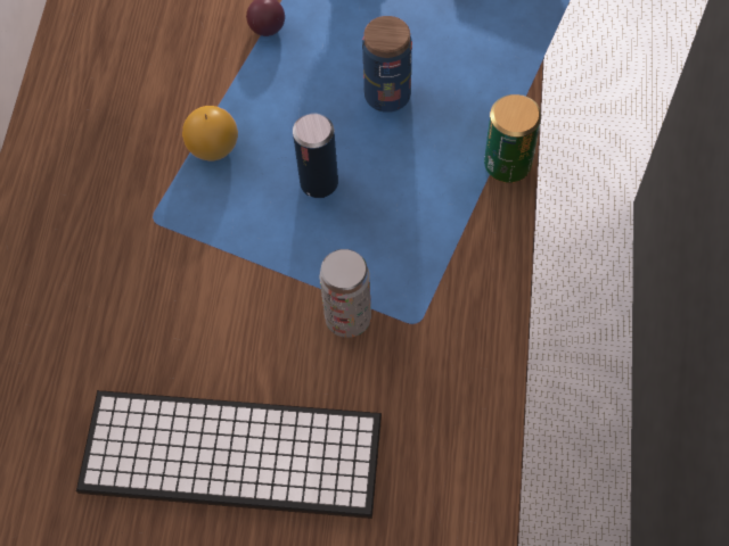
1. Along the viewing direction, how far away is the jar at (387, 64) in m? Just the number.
1.52
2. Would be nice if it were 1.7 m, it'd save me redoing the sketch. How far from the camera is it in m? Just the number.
1.52
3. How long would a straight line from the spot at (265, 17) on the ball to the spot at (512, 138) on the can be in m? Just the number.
0.42
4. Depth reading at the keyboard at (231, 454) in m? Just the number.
1.39
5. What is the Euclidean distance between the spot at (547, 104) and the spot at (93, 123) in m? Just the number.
1.22
